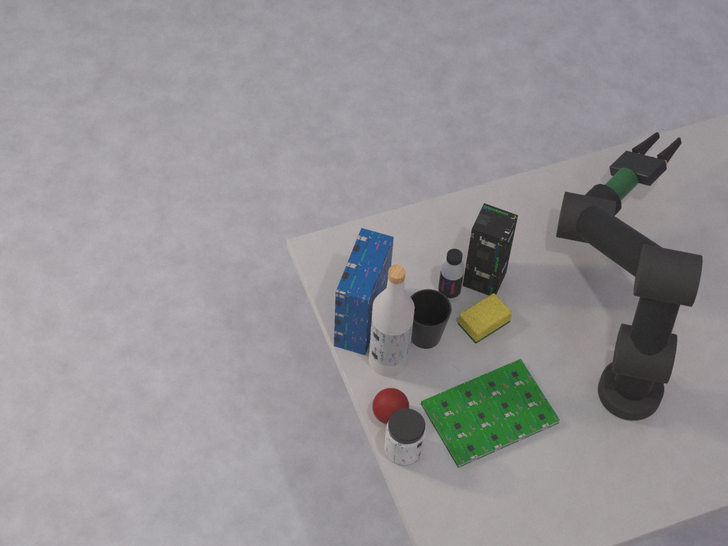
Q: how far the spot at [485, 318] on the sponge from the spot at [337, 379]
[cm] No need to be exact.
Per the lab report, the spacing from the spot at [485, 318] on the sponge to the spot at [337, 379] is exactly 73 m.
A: It looks closer to 73 centimetres, so I'd double-check that 73 m.
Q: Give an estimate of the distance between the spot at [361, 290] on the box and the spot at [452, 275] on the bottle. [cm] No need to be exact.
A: 23 centimetres.
